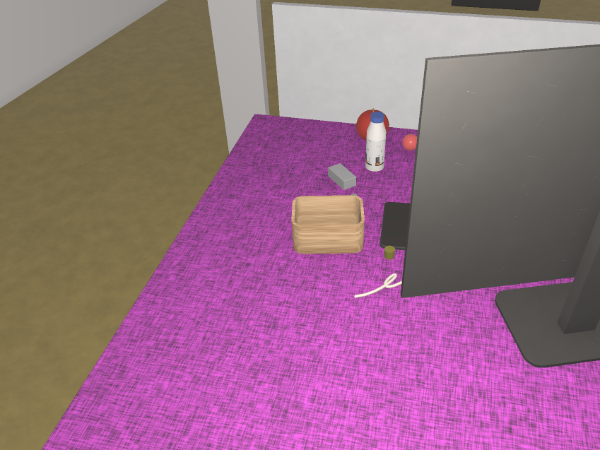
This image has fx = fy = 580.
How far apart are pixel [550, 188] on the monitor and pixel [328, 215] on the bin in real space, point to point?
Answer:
Roughly 0.509 m.
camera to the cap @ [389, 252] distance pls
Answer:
Roughly 1.11 m.
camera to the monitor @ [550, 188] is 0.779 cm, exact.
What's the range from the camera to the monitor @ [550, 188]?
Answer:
Roughly 0.779 m. The 0.779 cm figure must have the wrong number or unit.
